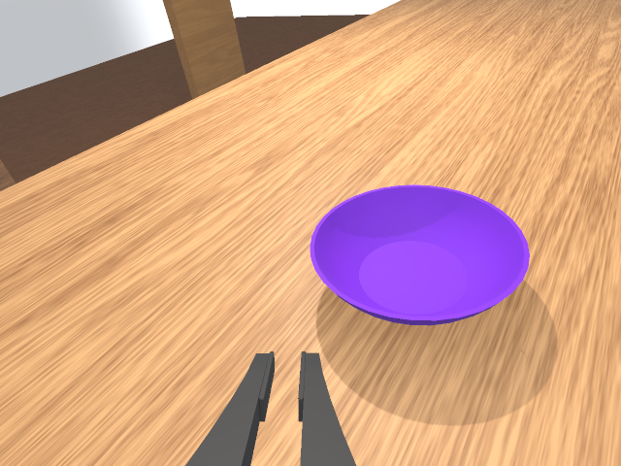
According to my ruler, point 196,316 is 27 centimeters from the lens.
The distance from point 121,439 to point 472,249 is 24 centimeters.
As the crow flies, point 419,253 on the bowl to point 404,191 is 5 centimeters.
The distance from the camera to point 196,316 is 27 centimeters.
